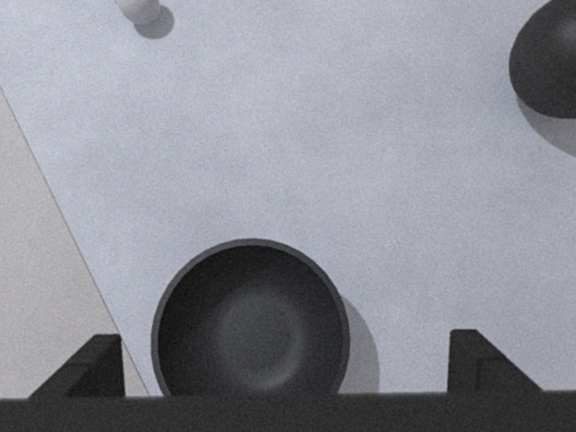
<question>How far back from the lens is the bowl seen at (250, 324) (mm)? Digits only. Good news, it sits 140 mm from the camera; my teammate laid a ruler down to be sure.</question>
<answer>140</answer>
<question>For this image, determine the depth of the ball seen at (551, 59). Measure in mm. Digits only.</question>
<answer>125</answer>
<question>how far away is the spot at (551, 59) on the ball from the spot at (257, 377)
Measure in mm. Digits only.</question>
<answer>141</answer>
